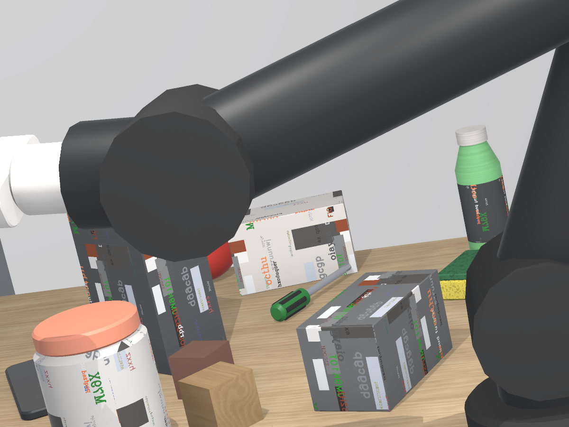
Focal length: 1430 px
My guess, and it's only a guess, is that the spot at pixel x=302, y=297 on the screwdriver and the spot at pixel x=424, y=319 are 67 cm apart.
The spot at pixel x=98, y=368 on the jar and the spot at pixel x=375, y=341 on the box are 20 cm apart.
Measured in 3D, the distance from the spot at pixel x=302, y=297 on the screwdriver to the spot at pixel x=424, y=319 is 24 cm.
